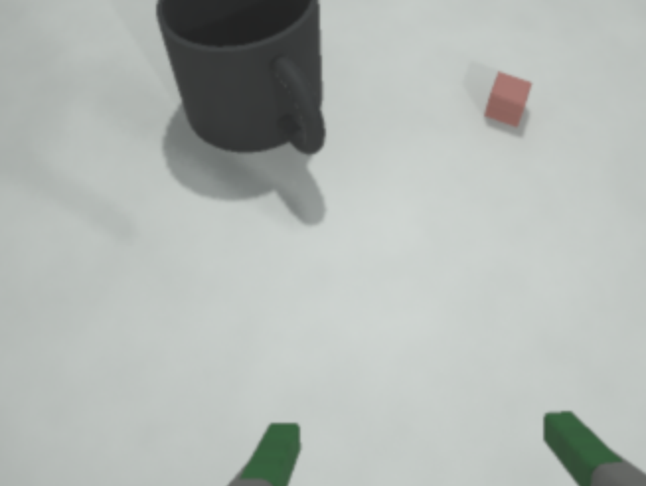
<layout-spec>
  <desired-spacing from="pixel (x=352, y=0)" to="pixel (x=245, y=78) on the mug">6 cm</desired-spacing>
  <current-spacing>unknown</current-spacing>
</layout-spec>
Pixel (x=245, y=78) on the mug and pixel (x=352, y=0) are 14.8 cm apart.
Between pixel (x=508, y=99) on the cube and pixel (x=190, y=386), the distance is 22 cm.
